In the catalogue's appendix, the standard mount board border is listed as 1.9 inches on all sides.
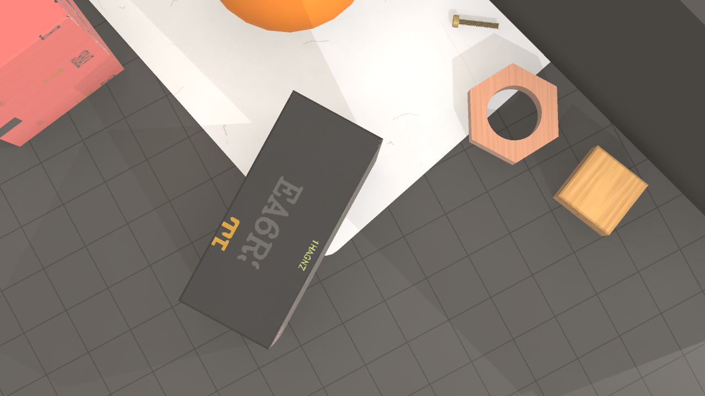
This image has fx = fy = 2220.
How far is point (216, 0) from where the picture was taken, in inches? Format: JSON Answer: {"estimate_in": 39.5}
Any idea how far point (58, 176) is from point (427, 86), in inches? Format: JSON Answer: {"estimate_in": 6.7}
